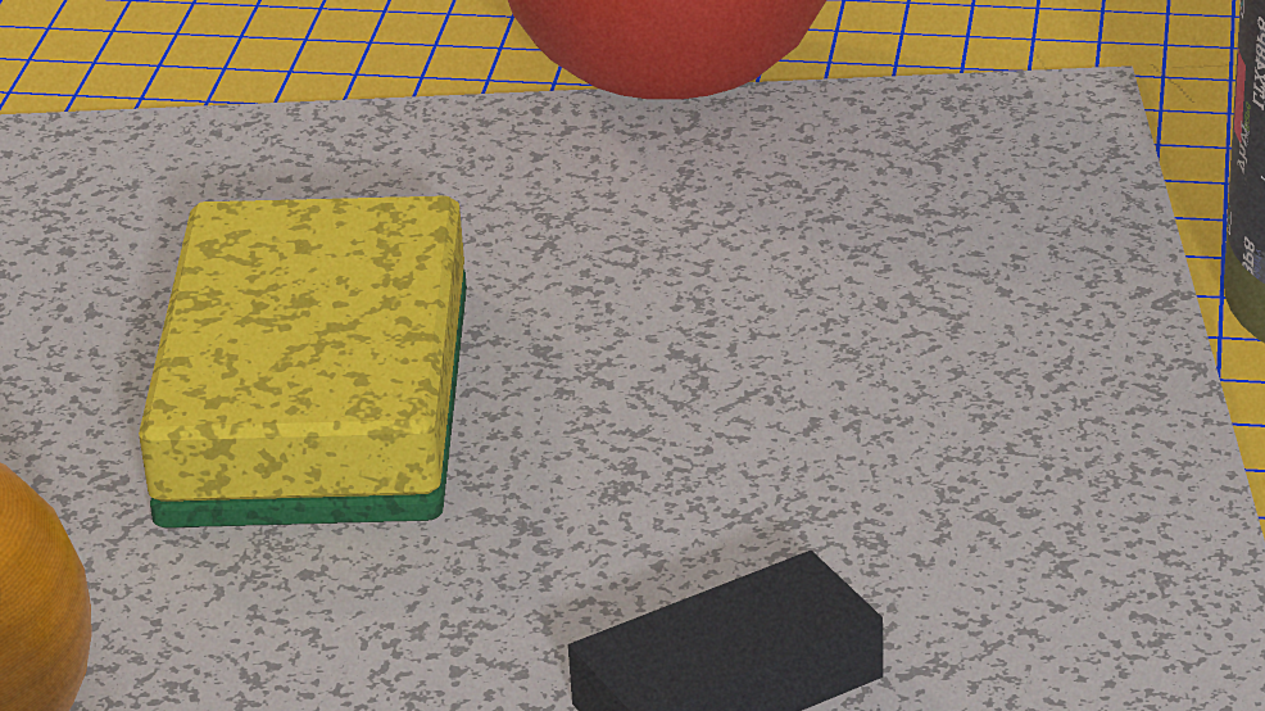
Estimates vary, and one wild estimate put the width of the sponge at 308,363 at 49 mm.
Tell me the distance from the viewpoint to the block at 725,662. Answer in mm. 658
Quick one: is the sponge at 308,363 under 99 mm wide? Yes
